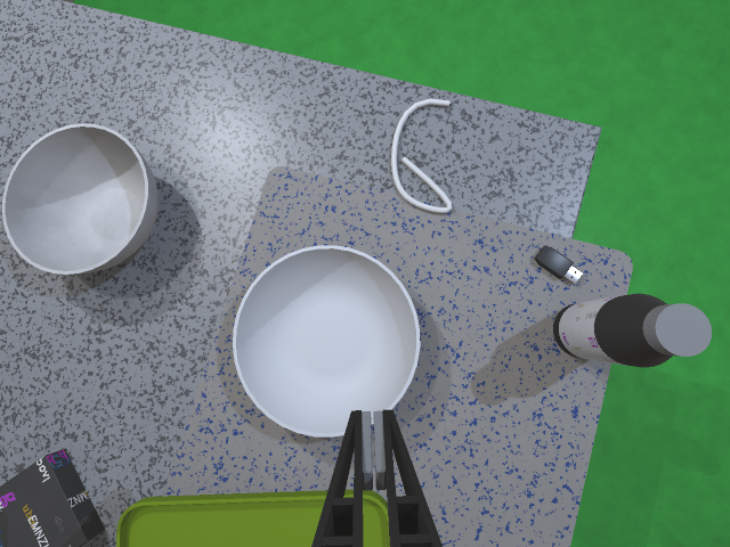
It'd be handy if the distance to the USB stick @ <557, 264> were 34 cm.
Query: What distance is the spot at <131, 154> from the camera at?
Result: About 41.2 cm.
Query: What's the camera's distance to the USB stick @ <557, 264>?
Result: About 38.2 cm.
